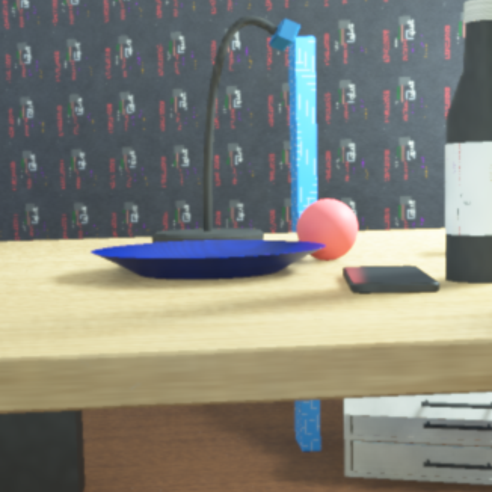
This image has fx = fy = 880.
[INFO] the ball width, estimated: 6.3 centimetres
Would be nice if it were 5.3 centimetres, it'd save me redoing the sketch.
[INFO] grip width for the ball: 6.3 centimetres
